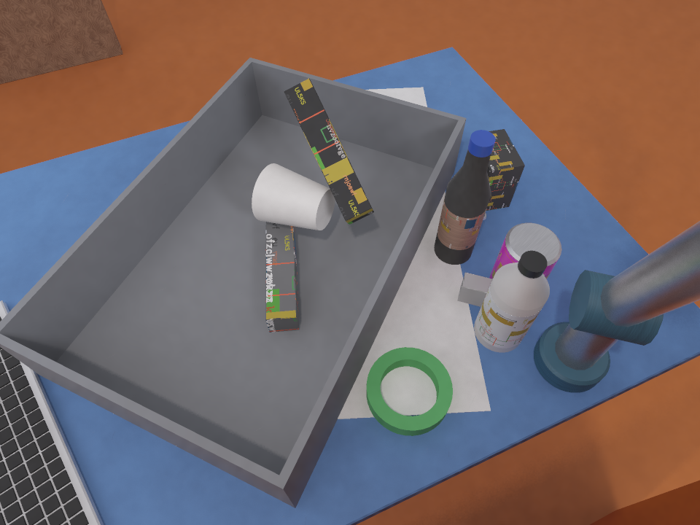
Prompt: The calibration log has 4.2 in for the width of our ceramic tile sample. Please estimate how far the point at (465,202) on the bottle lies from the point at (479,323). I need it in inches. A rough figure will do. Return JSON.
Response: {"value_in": 7}

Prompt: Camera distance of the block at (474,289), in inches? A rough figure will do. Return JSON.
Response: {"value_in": 28}

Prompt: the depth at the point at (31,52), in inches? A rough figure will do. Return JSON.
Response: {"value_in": 80}

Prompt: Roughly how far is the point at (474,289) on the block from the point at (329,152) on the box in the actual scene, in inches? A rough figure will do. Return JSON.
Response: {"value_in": 11}

